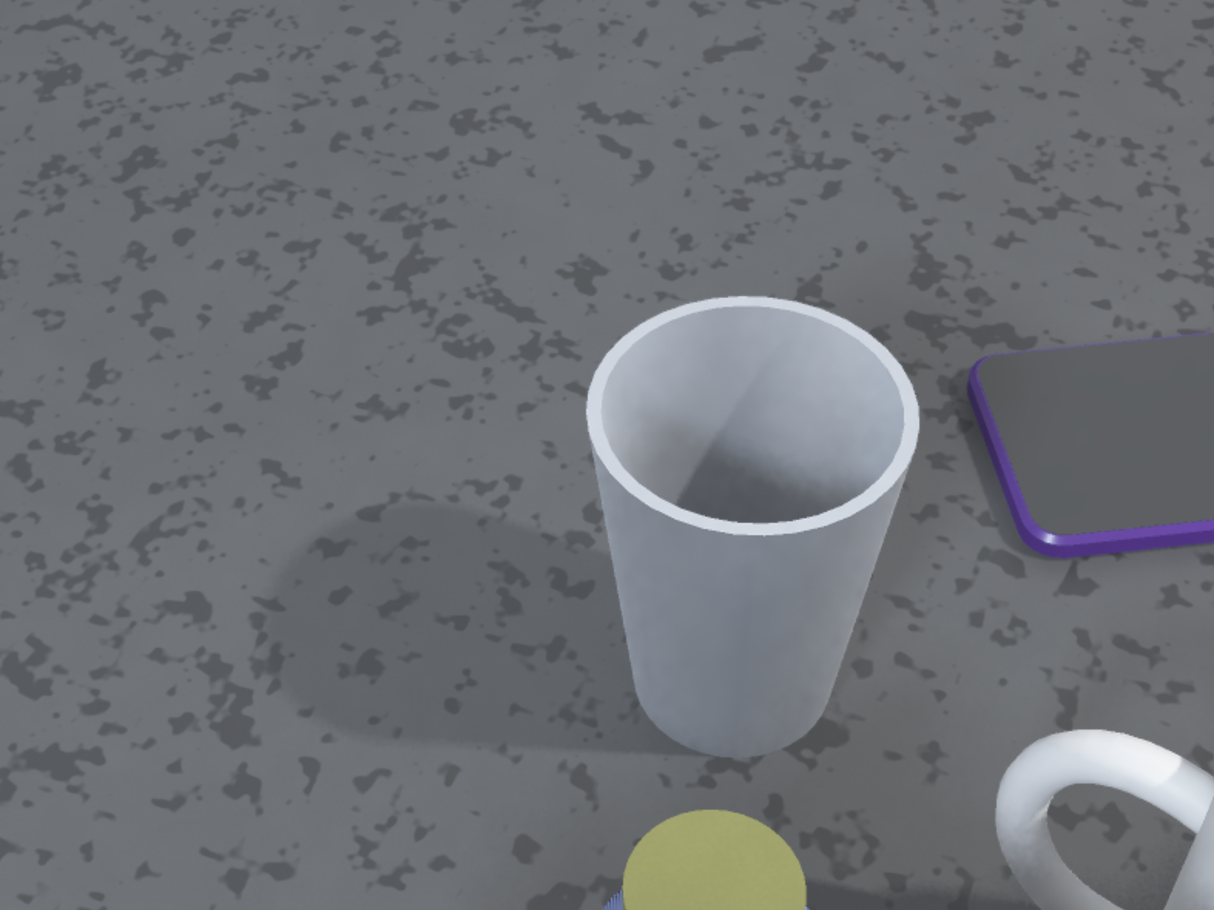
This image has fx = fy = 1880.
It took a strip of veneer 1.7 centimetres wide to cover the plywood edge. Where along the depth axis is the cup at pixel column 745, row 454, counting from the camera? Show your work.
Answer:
Actual span ≈ 10.2 cm
Endpoints: (649, 716), (792, 301)
Span in pixels = √((792 - 649)² + (716 - 301)²) = 439 px
Distance from the camera = focal length × actual span / span in pixels = 1880 × 10.2 / 439 = 43.7 cm
